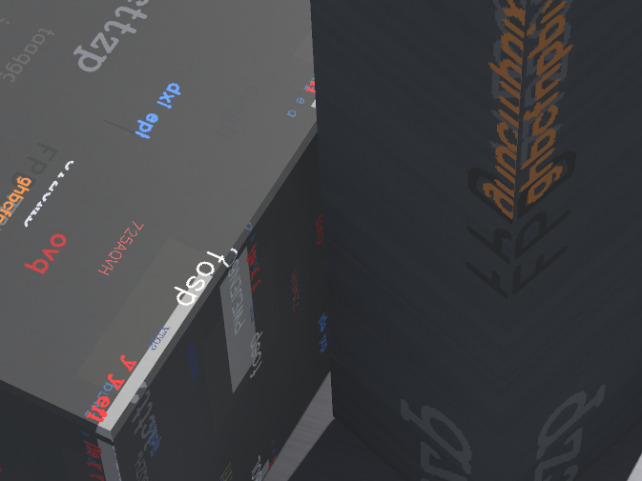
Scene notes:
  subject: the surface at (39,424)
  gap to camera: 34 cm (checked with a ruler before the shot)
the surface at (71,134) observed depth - 36 cm
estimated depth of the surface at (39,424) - 34 cm
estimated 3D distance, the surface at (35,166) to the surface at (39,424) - 4 cm
